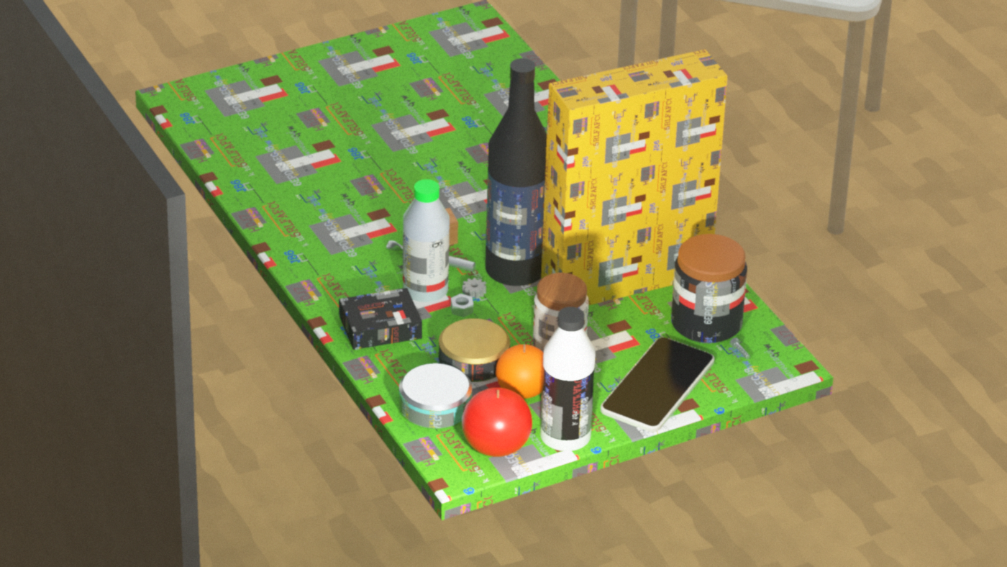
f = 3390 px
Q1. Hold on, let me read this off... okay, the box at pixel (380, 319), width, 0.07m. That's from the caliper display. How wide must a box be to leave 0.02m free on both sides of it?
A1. 0.11m

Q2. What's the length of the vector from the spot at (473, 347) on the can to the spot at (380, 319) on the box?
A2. 0.1m

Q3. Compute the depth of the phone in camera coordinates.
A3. 3.04m

